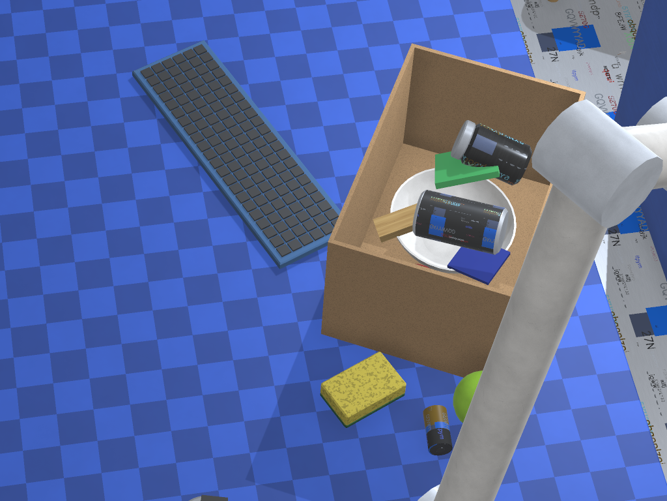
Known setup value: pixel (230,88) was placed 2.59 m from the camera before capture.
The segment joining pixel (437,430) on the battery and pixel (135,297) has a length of 0.43 m.
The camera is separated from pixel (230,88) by 2.59 m.
